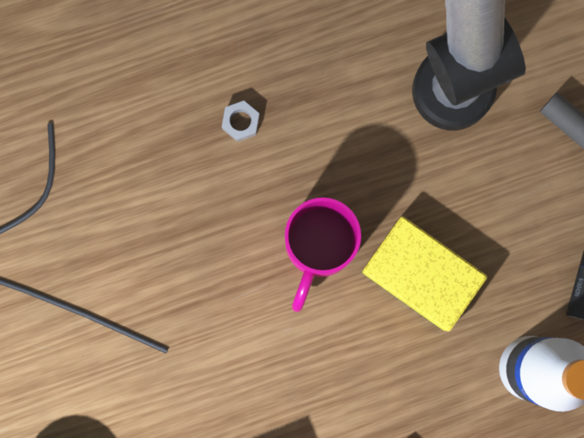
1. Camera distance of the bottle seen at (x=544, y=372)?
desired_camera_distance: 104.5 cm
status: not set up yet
107.8 cm
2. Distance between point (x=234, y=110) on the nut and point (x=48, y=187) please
18.8 cm
